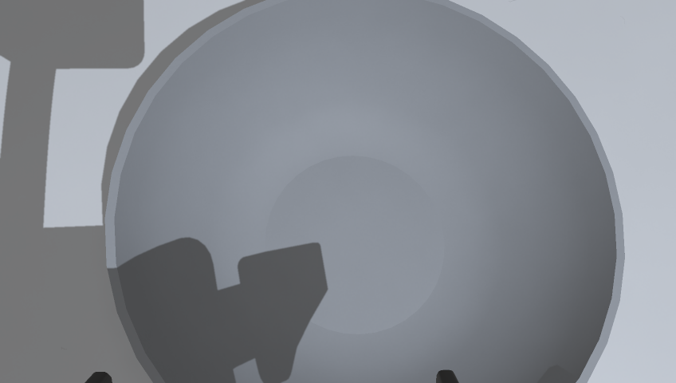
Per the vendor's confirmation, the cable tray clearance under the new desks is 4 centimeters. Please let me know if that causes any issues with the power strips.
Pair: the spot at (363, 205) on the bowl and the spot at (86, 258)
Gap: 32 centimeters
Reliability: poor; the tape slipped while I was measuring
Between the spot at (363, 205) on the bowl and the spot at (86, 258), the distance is 11.3 centimeters.
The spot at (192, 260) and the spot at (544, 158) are 14.1 centimeters apart.
